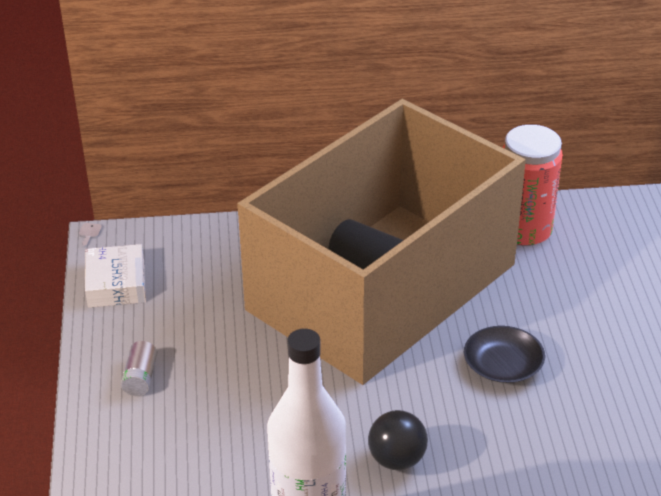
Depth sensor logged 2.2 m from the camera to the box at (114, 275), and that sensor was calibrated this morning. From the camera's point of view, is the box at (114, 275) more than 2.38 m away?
No
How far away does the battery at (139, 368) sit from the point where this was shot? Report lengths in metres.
The camera depth at the battery at (139, 368) is 2.03 m.
